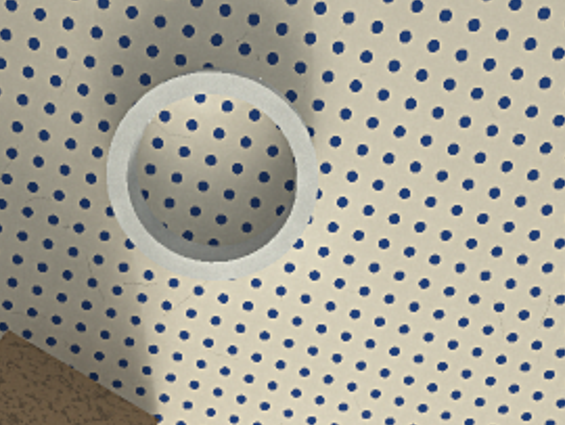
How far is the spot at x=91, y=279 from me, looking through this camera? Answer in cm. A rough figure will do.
Its depth is about 35 cm.
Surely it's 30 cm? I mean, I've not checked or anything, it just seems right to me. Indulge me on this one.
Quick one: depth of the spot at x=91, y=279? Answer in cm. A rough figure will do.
It's roughly 35 cm from the lens.
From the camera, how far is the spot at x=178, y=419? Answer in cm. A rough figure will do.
Depth: 37 cm.
